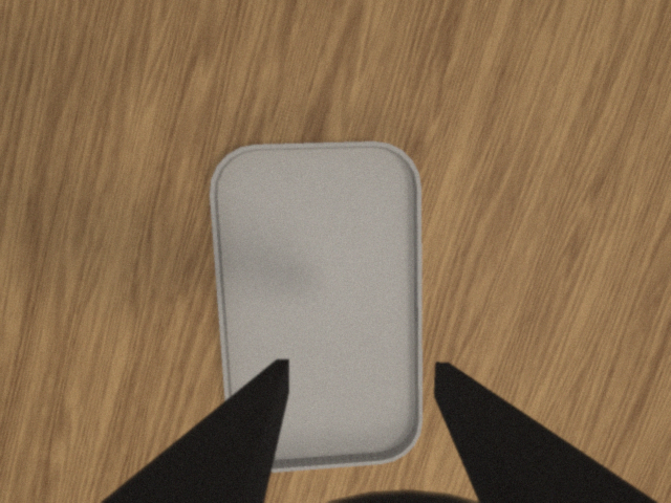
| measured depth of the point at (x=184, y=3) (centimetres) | 23 |
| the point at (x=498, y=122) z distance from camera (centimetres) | 25 |
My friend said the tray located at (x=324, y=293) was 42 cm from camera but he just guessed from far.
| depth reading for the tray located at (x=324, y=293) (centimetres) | 26 |
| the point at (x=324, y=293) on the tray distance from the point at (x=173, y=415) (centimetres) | 12 |
